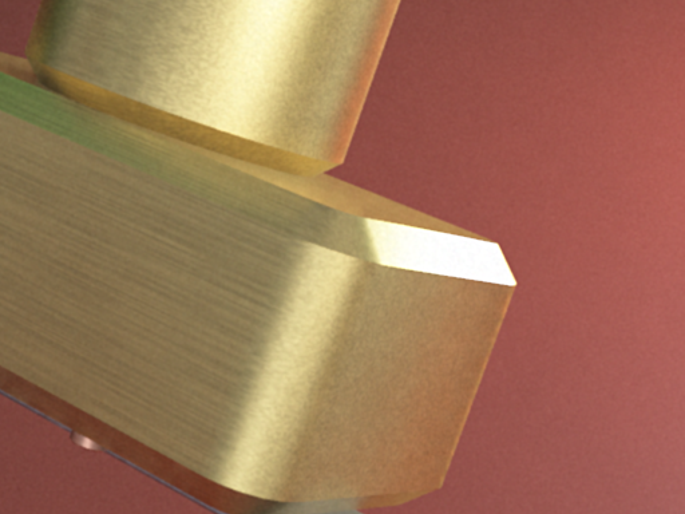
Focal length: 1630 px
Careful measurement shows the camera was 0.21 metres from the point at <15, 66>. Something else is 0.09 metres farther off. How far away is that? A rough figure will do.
0.3 metres.

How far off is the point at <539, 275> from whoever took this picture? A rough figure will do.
~0.86 metres.

